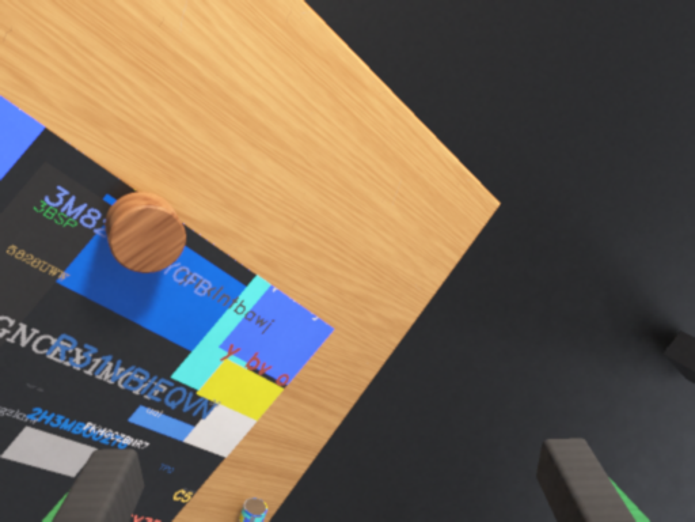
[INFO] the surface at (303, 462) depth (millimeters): 462
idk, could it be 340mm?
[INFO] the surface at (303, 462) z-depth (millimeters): 462
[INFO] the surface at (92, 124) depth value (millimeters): 276
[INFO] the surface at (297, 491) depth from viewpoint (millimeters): 1407
